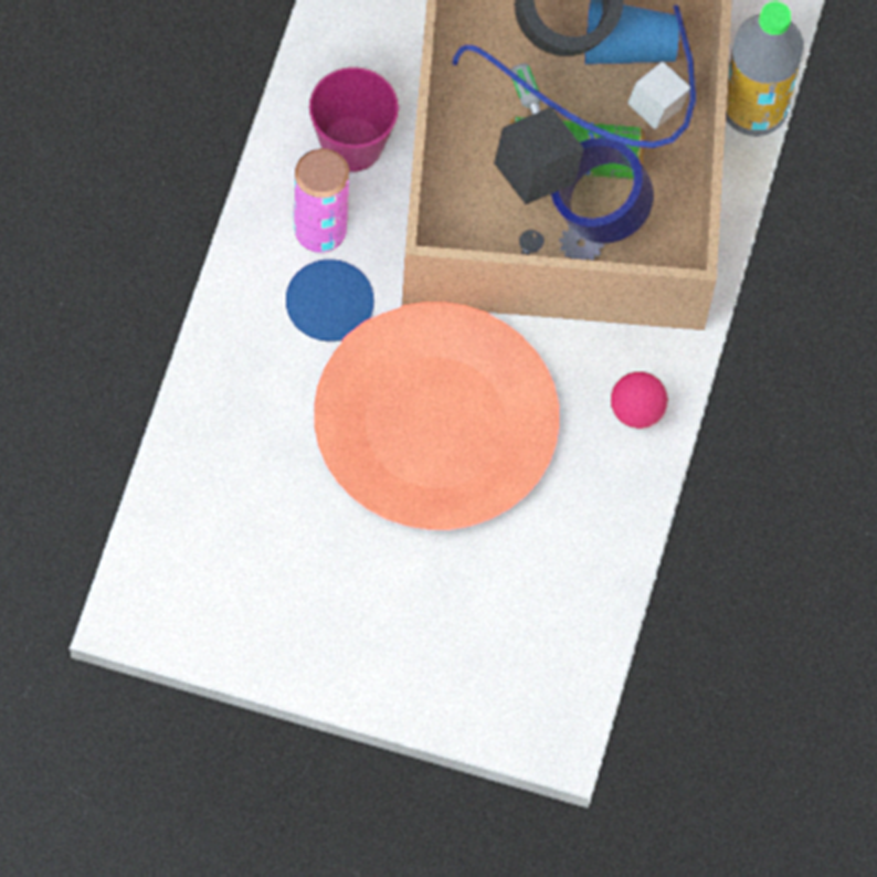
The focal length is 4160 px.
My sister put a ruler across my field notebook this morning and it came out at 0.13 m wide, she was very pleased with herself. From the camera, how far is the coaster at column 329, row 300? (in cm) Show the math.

Real size ≈ 8.6 cm
Edges: (285, 299), (373, 299)
Apparent size = 373 - 285 = 88 px
Distance = focal length × real size / apparent size = 4160 × 8.6 / 88 = 406.5 cm
